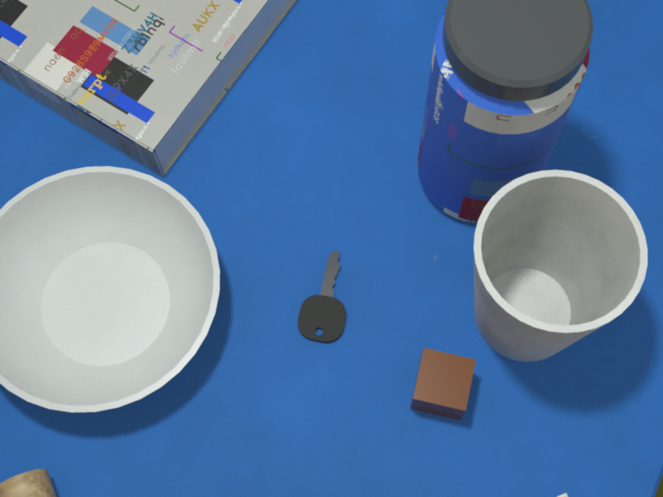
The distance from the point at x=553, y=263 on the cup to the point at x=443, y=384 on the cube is 0.083 meters.
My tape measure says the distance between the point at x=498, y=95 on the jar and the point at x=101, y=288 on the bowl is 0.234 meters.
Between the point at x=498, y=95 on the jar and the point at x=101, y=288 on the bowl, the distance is 0.234 meters.
